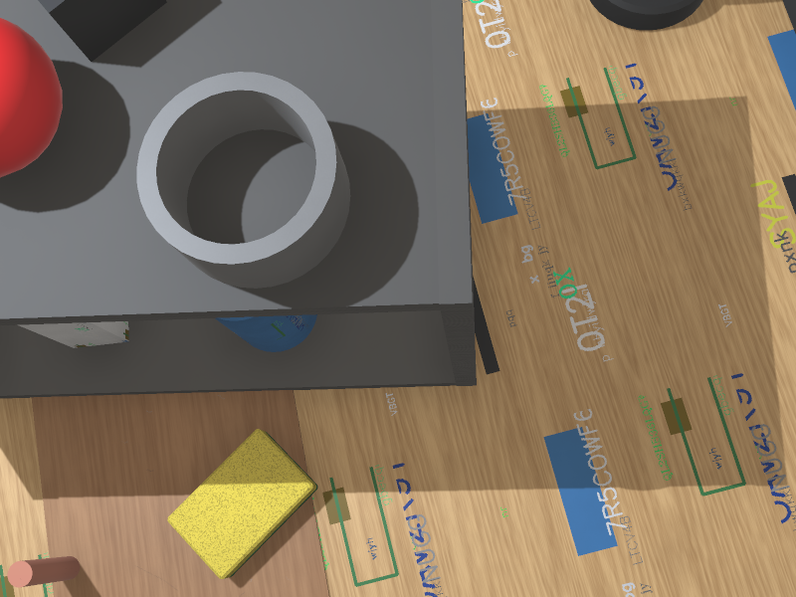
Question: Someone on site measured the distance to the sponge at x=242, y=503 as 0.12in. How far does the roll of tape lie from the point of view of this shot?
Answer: About 19.1in

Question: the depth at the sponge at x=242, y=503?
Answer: About 29.2in, going by the photo. Is 0.12in a typo?

